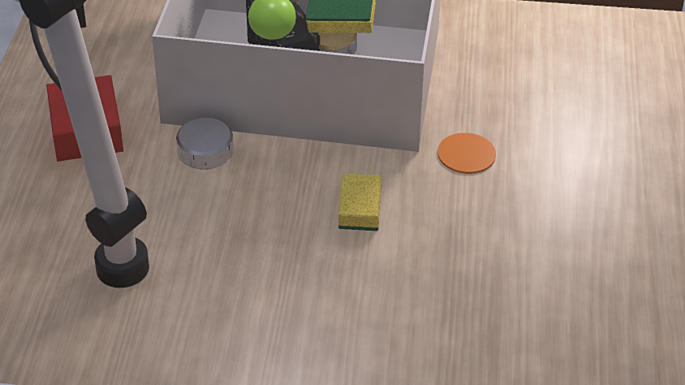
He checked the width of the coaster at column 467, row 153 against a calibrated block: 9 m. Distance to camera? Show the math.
9 m can't be right, so I'll go by the picture.
Actual span ≈ 8.6 cm
Opposite edges: (437, 153), (495, 153)
Span in the image = 495 − 437 = 58 px
Focal length ≈ 1420 px
Distance = focal length × actual span ÷ span in the image = 1420 × 8.6 ÷ 58 = 210.6 cm
